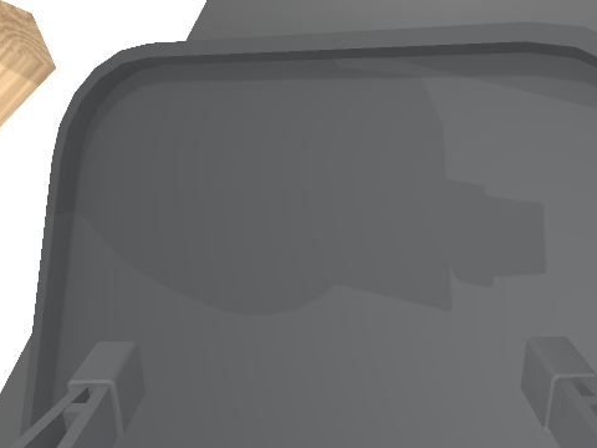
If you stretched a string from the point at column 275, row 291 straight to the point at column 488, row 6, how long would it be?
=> 0.125 meters
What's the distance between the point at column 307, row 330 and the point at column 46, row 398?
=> 0.14 meters
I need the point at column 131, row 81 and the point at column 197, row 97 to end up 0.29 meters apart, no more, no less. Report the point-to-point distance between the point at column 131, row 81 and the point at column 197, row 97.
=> 0.039 meters
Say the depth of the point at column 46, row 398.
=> 0.259 meters
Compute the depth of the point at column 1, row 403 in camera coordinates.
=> 0.283 meters
